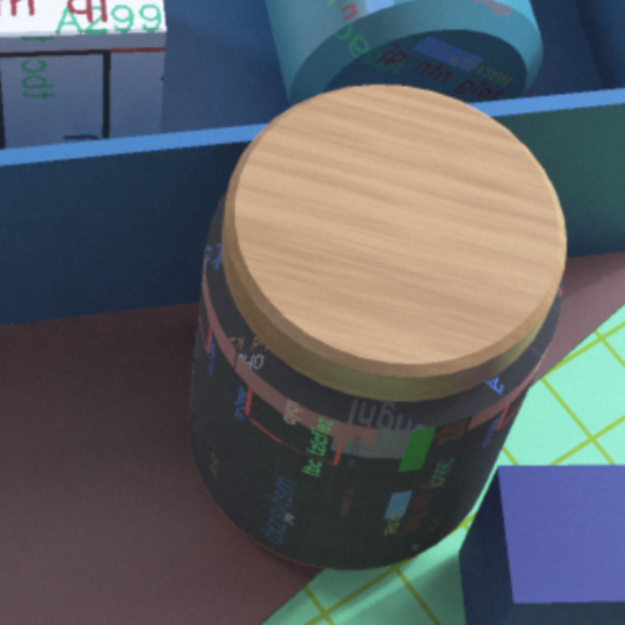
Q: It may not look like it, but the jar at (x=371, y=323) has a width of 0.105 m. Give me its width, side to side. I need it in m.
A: 0.105
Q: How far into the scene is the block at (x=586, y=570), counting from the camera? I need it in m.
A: 0.556
